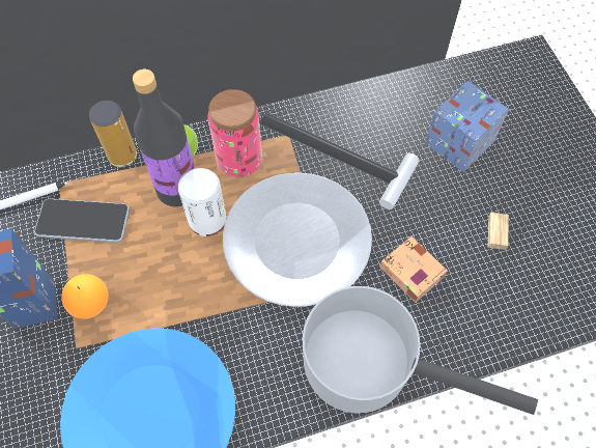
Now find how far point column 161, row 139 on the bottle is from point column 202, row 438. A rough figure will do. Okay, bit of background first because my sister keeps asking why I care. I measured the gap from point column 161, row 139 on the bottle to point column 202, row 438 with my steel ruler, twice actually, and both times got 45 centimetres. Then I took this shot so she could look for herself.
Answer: I'll go with the given 45 centimetres.
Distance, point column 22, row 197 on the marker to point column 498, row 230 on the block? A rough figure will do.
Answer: Straight line: 83 centimetres.
